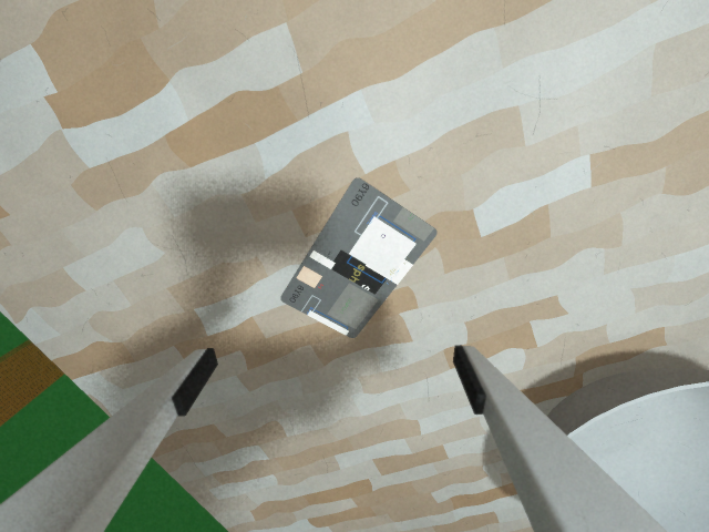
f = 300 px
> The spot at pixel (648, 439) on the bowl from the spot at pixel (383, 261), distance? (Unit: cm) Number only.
24.7
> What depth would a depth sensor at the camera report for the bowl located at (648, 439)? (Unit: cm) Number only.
22.1
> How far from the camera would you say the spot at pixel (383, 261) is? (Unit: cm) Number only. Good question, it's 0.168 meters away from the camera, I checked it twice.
16.8
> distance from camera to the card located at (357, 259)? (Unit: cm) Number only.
16.8
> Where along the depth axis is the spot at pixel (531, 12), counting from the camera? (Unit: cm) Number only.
12.3
